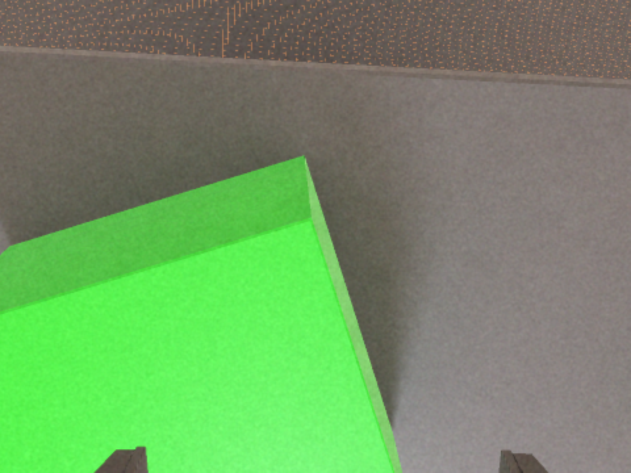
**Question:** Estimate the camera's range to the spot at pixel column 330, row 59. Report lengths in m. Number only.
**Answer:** 1.213

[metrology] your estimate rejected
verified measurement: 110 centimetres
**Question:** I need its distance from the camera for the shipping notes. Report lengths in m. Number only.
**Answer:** 1.1

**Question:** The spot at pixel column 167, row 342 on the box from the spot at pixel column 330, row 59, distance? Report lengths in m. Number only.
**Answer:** 0.954

